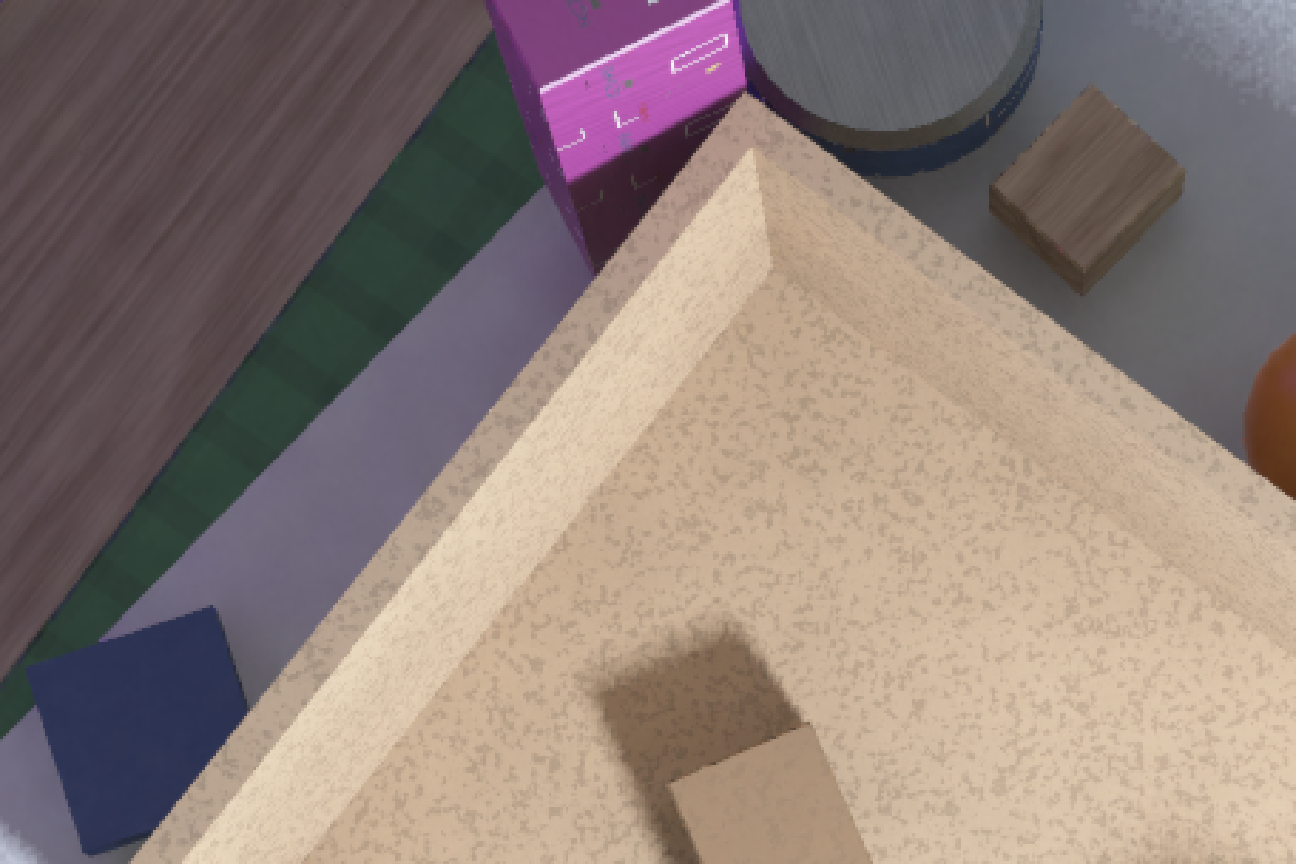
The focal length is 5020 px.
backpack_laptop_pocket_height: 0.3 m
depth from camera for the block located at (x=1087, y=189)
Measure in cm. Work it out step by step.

Actual size ≈ 4.3 cm
Endpoints: (1030, 249), (1141, 131)
Size in the image = √((1141 - 1030)² + (249 - 131)²) = 162 px
Depth = focal length · actual size / size in the image = 5020 · 4.3 / 162 = 133.2 cm
